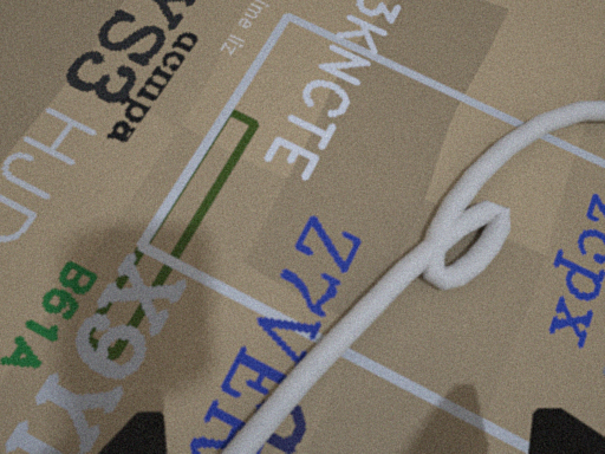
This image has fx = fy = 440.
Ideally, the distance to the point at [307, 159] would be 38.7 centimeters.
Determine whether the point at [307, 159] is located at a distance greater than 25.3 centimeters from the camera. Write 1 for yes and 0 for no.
0
